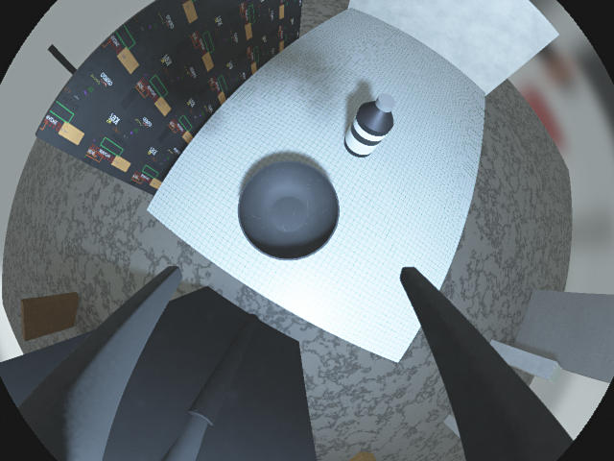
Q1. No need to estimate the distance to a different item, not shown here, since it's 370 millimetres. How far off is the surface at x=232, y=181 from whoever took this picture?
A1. 384 millimetres.

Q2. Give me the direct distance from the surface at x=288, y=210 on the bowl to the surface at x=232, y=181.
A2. 125 millimetres.

